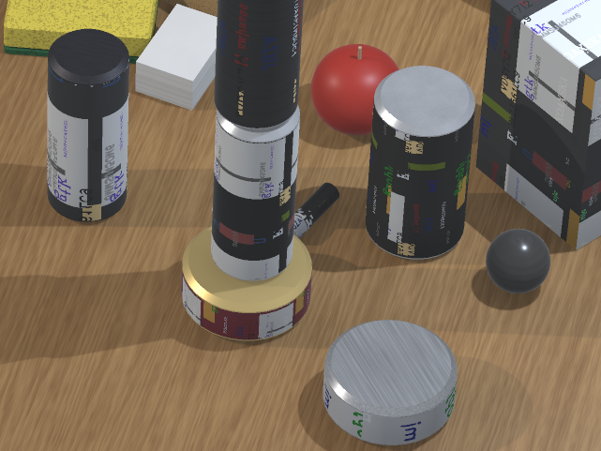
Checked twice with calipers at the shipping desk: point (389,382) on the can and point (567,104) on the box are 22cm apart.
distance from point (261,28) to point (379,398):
26cm.
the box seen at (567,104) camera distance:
304cm.
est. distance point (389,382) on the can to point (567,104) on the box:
22cm.
